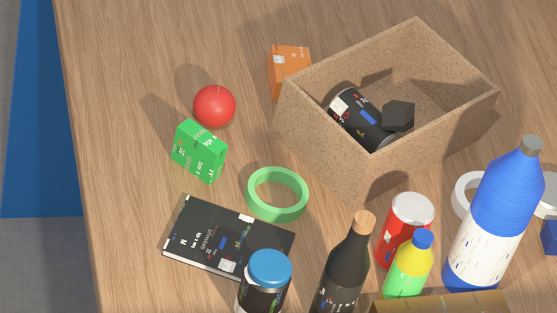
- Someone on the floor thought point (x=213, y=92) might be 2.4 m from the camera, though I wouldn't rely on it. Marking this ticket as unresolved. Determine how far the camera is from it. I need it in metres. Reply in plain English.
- Depth: 2.38 m.
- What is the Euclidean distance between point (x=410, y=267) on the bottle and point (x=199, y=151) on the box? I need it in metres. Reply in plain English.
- Around 0.38 m.
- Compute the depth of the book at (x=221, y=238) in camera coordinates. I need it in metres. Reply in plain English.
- 2.25 m from the camera.
